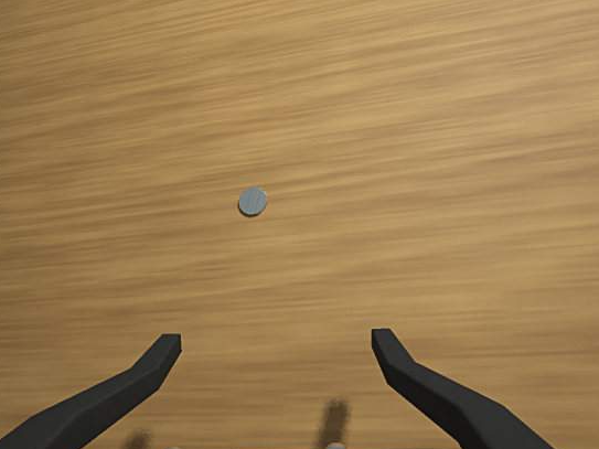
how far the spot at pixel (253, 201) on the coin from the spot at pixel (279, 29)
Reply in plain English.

They're about 13.2 cm apart.

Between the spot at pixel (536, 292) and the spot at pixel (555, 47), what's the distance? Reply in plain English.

About 14.7 cm apart.

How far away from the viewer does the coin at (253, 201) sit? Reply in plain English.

The depth is 23 cm.

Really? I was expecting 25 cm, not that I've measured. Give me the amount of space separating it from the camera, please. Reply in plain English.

Roughly 23 cm.

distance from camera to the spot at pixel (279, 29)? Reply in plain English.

I'd say 26.3 cm.

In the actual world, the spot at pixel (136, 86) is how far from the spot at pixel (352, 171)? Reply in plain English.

About 17.8 cm.

